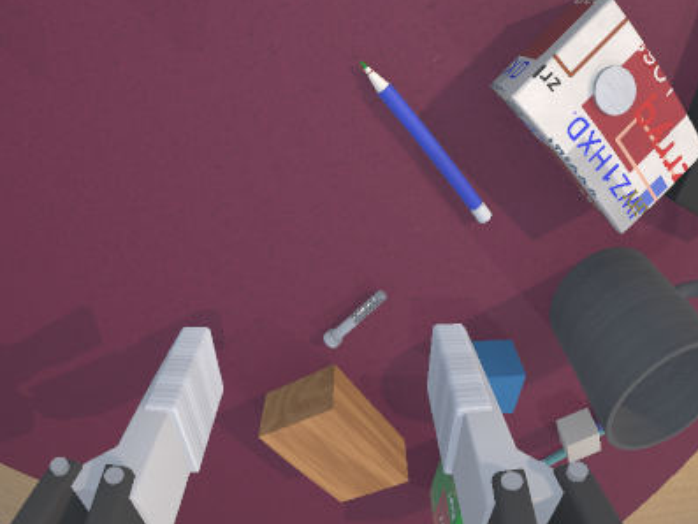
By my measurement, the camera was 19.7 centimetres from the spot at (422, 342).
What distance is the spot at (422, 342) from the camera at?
I'll go with the given 19.7 centimetres.
